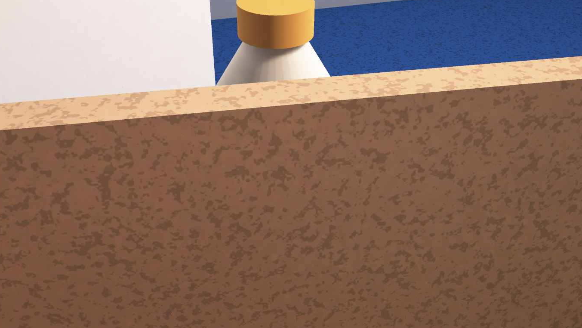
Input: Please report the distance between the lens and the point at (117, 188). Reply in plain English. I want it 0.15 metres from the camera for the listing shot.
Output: 0.135 metres from the camera.
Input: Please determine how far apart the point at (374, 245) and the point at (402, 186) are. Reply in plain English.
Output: Somewhere around 0.02 metres.
